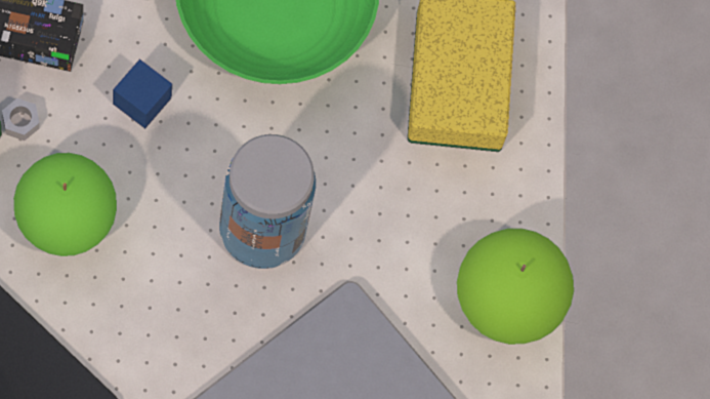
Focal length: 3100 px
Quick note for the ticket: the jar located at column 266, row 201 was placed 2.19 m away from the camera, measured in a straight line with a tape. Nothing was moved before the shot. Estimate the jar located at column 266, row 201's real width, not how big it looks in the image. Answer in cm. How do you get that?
Depth = 219.0 cm, as given
Edges: (223, 192), (310, 210)
Size in pixels = √((310 − 223)² + (210 − 192)²) = 89 px
True size = depth × size in pixels / focal length = 219.0 × 89 / 3100 = 6.3 cm
